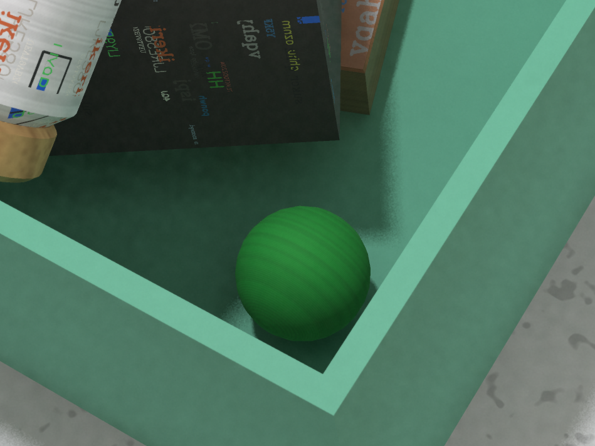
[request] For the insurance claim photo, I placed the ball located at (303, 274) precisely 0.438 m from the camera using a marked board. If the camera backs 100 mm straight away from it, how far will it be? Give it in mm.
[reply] 538 mm.
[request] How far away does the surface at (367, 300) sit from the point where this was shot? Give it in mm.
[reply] 474 mm.
